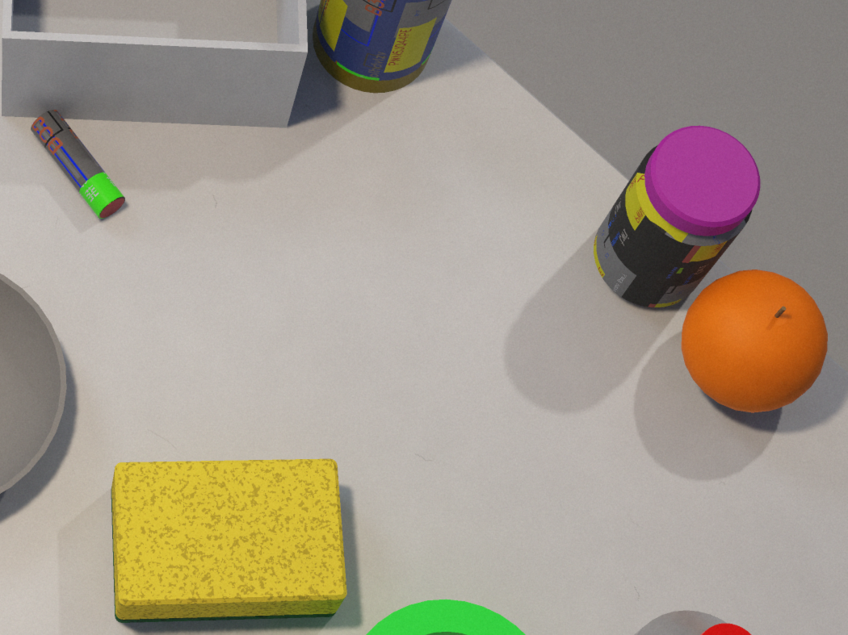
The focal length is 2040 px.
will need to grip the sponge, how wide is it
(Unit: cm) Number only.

8

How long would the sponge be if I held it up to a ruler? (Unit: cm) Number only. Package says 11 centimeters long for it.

11

